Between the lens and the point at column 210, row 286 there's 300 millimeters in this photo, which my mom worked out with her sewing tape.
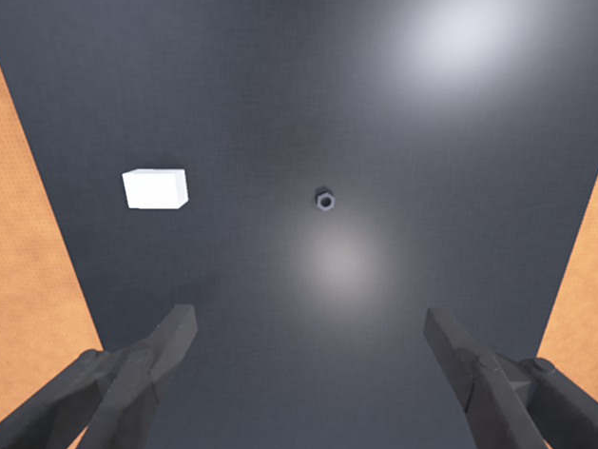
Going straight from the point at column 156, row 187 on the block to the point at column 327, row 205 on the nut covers 152 millimeters.
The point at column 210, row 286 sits 300 millimeters from the camera.
